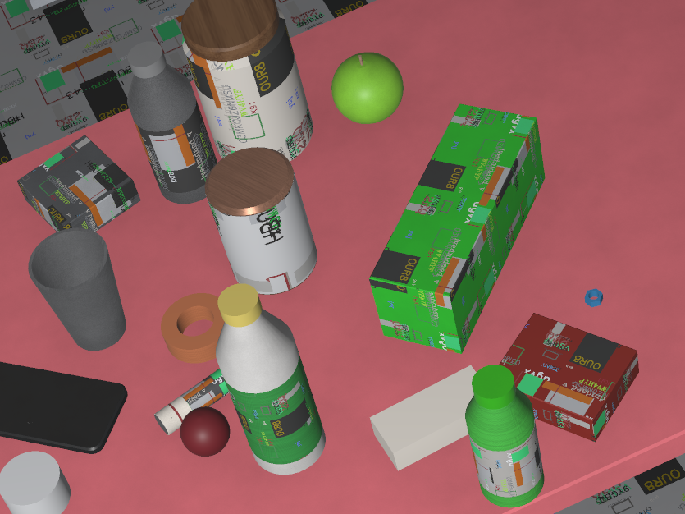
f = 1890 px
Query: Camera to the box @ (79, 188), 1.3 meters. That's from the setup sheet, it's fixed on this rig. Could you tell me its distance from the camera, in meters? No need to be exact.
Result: 1.3 meters
